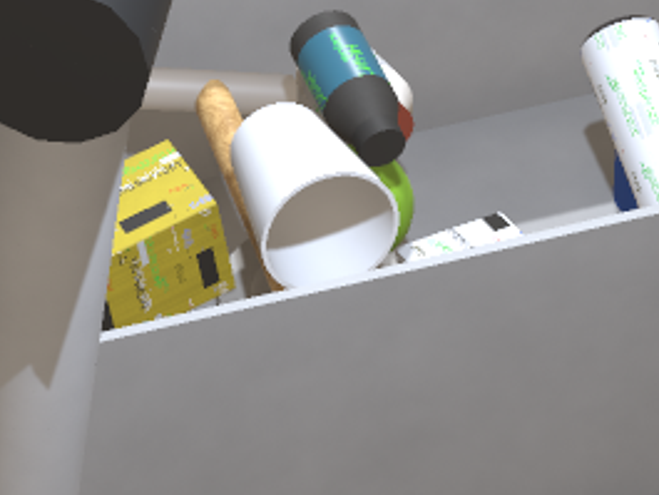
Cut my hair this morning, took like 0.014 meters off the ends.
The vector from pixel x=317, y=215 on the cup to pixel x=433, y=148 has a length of 0.27 meters.
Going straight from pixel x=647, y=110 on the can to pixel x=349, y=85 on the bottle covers 0.19 meters.
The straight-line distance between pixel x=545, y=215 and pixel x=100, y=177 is 0.74 meters.
